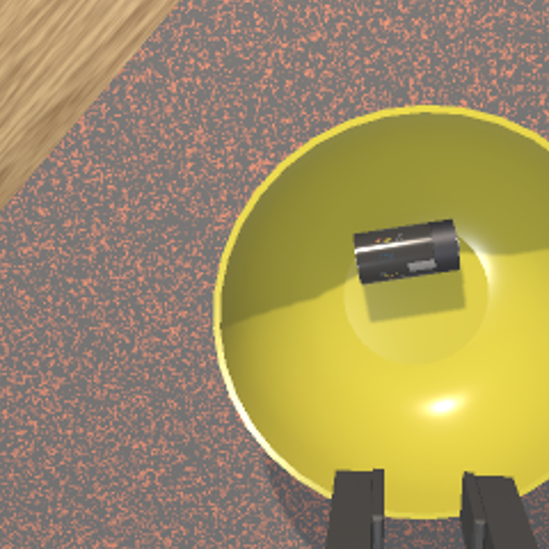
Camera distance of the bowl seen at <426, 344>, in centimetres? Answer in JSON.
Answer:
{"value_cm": 38.7}
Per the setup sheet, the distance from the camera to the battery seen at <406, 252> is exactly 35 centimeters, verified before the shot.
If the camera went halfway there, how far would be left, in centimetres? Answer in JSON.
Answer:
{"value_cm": 17.5}
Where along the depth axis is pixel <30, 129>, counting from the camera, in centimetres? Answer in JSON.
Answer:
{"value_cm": 113.6}
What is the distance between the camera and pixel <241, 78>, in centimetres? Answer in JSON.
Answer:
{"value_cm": 37.8}
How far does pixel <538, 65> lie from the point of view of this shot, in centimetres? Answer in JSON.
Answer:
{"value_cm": 35.7}
